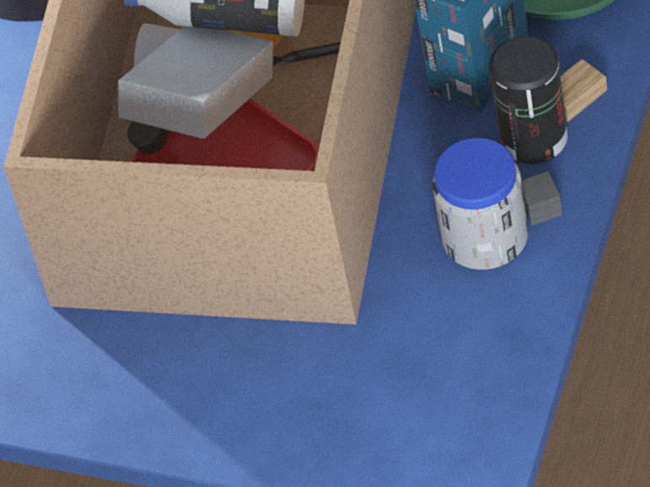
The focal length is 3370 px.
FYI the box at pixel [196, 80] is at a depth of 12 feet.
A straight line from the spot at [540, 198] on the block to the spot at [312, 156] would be 0.9 feet long.
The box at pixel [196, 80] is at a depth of 12 feet.
